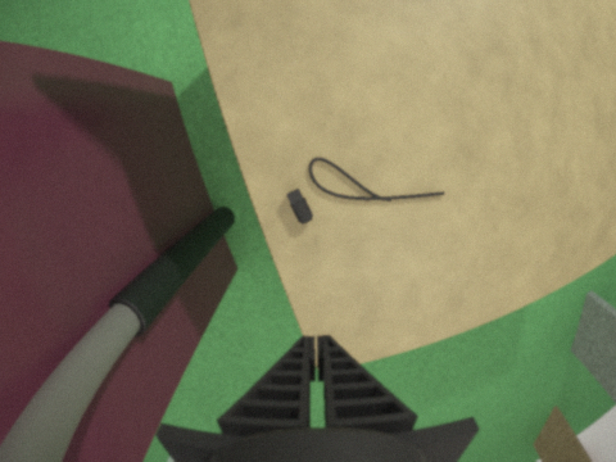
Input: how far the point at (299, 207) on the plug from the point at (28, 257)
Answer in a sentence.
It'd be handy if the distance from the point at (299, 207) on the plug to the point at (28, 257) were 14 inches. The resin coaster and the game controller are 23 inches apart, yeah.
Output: I'd say 16.6 inches.
